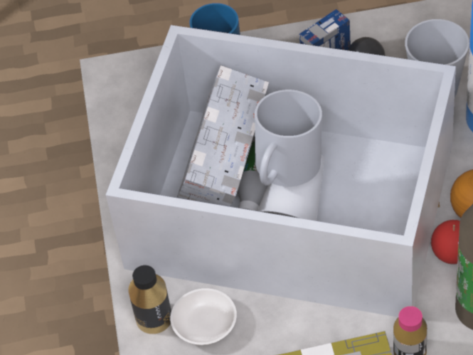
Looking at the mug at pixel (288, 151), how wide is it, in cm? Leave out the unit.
9
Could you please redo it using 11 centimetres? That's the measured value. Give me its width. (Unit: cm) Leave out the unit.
11
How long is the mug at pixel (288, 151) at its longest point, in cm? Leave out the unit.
16
